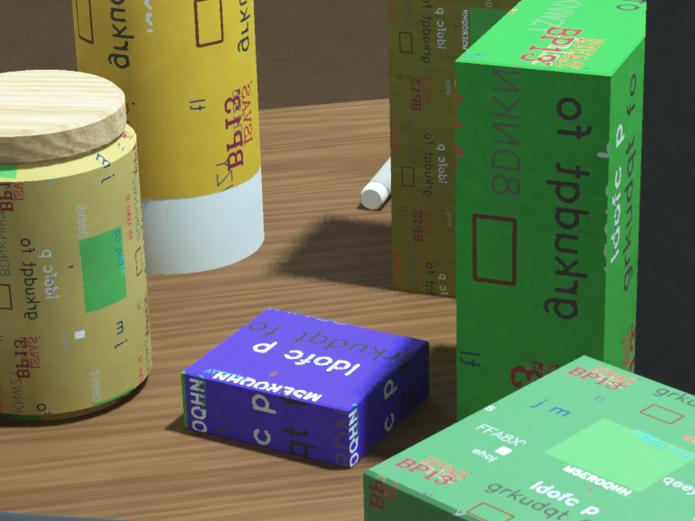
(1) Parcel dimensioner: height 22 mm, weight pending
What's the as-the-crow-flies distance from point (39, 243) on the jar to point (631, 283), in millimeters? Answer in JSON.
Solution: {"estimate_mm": 242}
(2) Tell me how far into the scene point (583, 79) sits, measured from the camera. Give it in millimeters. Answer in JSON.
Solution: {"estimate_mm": 757}
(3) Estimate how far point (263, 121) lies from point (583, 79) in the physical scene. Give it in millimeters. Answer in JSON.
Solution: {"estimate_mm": 481}
